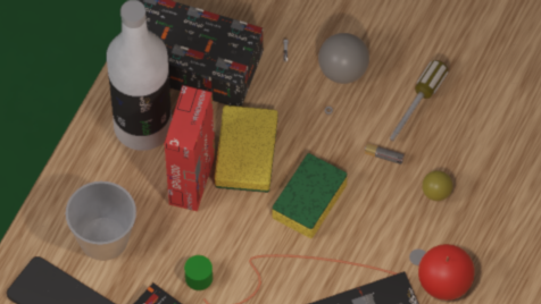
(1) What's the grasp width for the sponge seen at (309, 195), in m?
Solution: 0.07 metres
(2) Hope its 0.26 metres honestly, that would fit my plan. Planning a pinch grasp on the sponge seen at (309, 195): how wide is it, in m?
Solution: 0.07 metres
